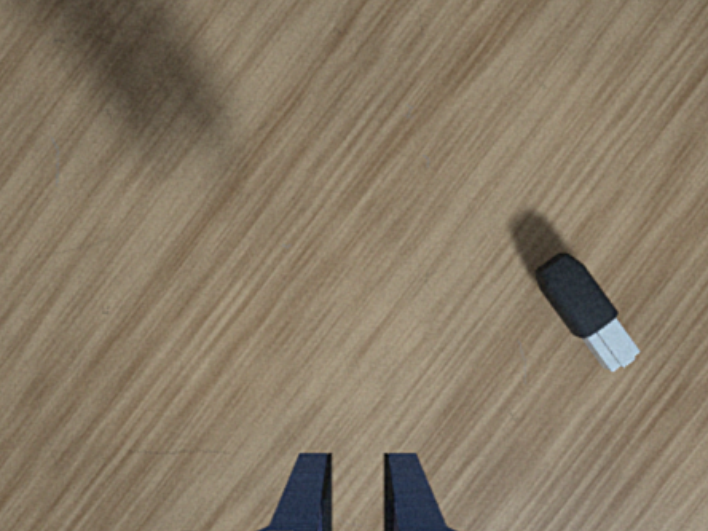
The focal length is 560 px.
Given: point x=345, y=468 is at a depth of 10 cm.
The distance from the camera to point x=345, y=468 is 10 cm.
